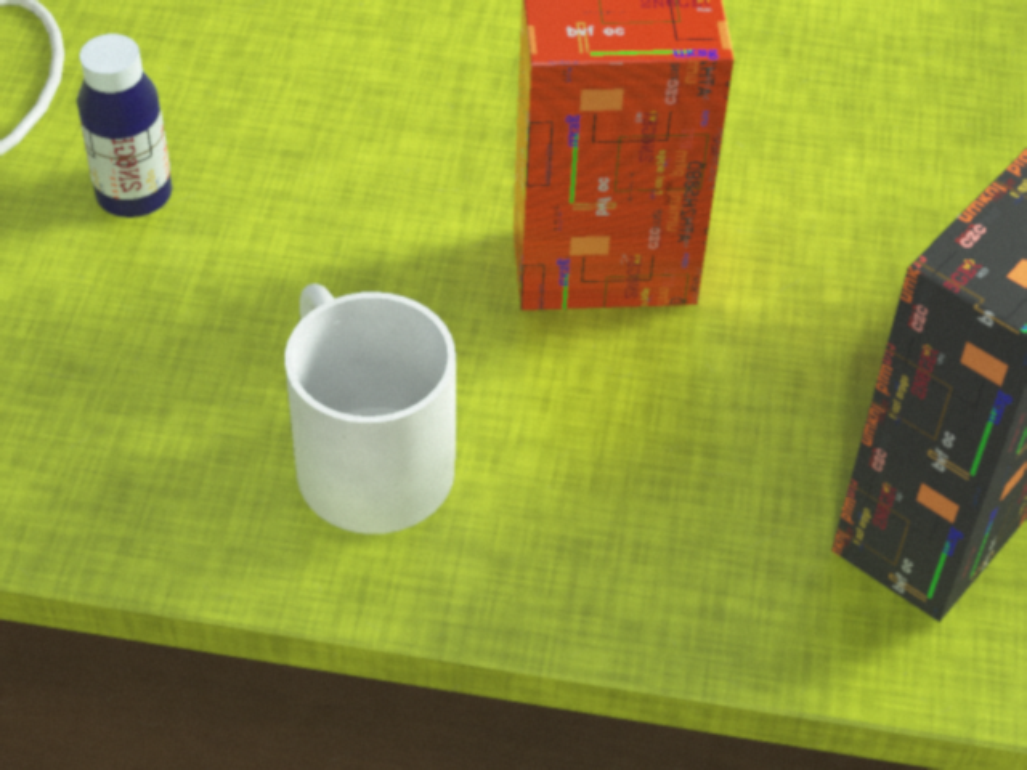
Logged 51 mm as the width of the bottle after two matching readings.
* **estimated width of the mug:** 91 mm
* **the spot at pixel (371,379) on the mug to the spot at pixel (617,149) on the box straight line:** 202 mm
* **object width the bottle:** 51 mm
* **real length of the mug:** 141 mm
